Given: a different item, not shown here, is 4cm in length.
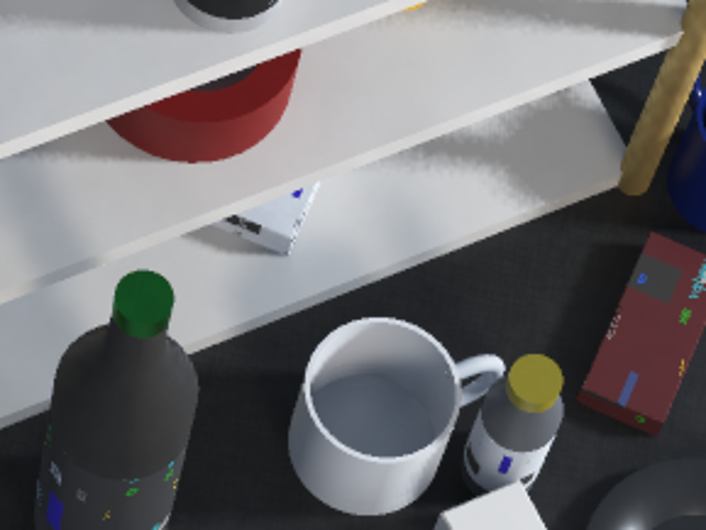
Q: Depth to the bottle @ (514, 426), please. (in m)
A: It's roughly 2.24 meters from the lens.
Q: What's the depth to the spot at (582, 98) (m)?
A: Somewhere near 2.43 meters.
